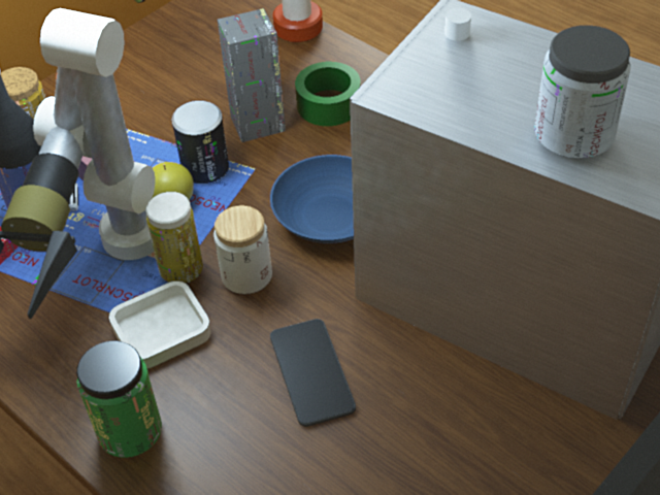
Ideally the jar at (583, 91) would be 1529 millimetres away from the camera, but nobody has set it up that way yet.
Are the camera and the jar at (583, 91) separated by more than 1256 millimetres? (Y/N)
N

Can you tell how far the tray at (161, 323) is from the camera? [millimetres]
1435 millimetres

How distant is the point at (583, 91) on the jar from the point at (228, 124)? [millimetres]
784 millimetres

